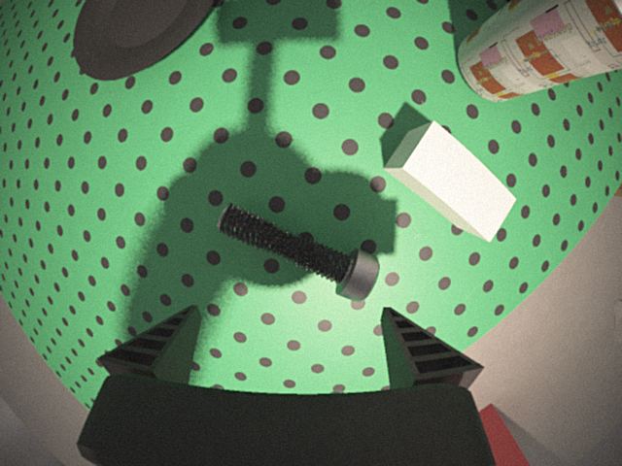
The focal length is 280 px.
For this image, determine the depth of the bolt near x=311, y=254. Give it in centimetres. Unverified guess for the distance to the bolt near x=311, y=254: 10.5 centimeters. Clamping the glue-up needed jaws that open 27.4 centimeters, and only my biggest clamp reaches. About 16 centimeters.
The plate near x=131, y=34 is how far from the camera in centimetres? Maybe 14.5 centimeters.
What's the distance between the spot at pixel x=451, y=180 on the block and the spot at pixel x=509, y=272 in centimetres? That's roughly 11.8 centimeters.
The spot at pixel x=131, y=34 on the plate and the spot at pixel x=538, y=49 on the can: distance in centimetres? About 26.1 centimeters, straight-line.
